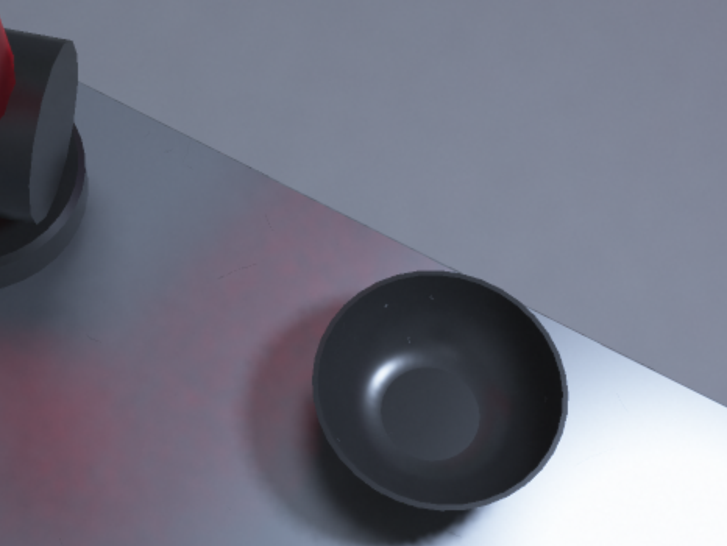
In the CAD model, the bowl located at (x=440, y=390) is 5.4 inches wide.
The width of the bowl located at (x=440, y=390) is 5.4 inches.
